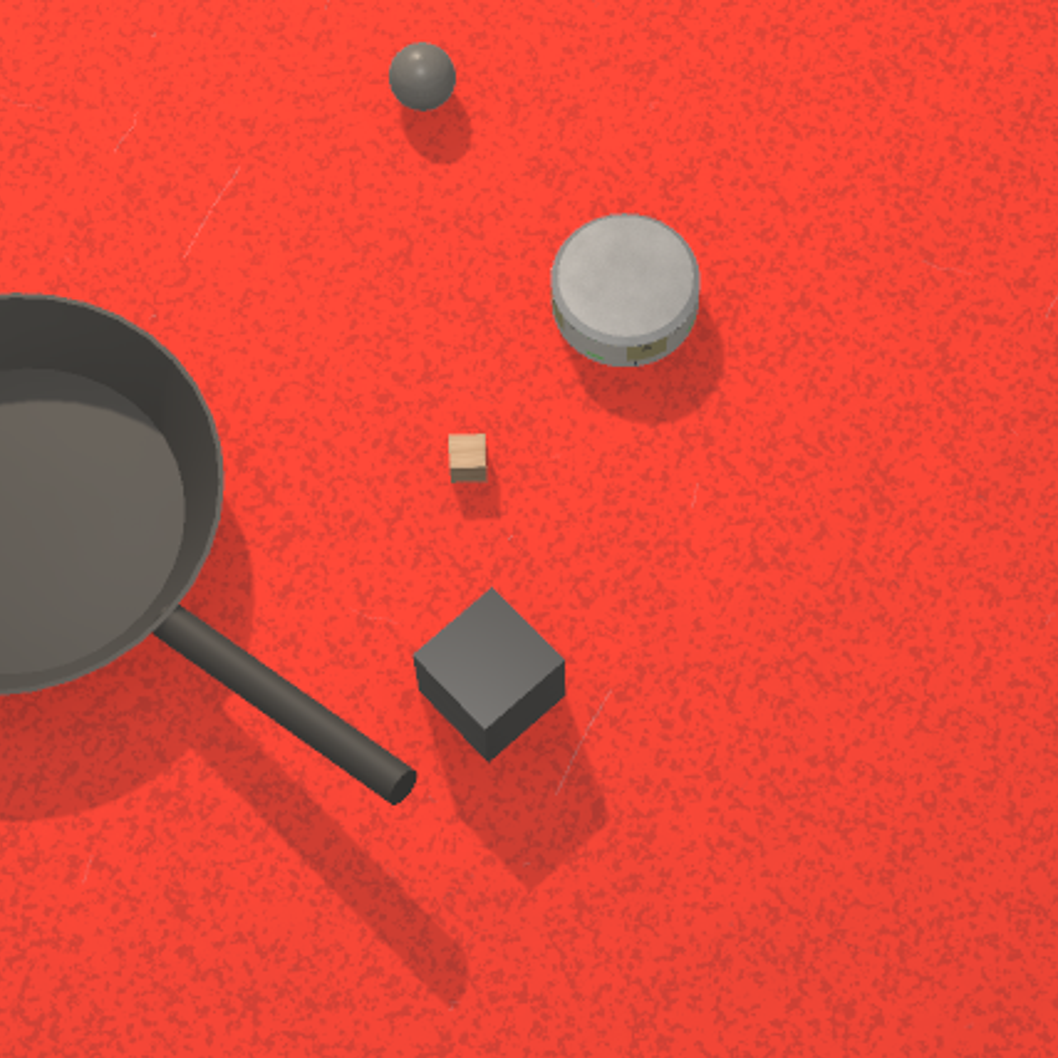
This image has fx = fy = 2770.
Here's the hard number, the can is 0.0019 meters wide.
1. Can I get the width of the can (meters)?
About 0.08 meters, going by the photo. Is 0.0019 meters a typo?
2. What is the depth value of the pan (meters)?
about 1.55 meters
